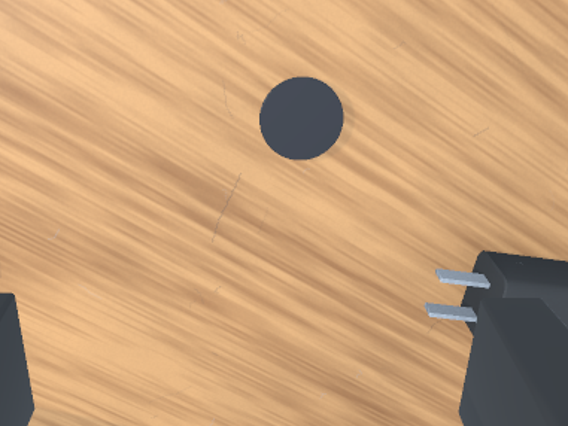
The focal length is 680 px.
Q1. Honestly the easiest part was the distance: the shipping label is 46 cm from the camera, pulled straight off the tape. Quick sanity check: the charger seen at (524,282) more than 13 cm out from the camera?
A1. Yes

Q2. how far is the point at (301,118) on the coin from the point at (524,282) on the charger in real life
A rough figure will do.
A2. 8 cm

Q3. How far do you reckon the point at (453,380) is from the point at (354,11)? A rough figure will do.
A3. 14 cm

